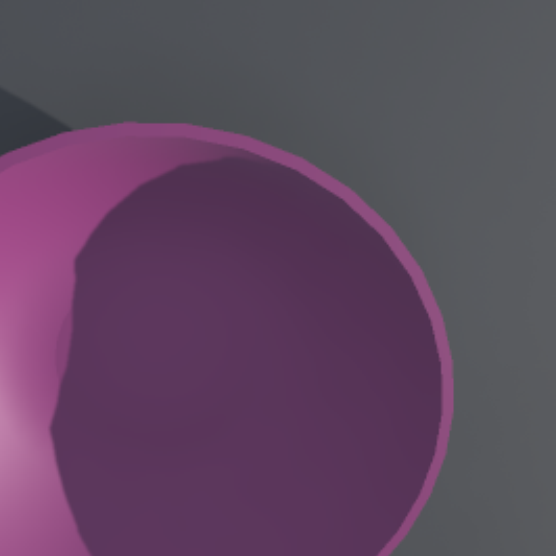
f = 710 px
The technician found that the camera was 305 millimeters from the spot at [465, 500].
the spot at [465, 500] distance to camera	305 millimeters
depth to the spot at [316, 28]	237 millimeters
